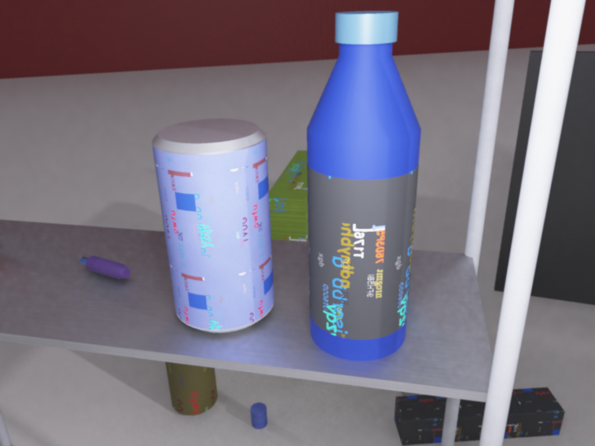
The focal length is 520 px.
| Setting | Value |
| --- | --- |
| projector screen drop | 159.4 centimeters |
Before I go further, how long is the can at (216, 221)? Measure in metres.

0.131

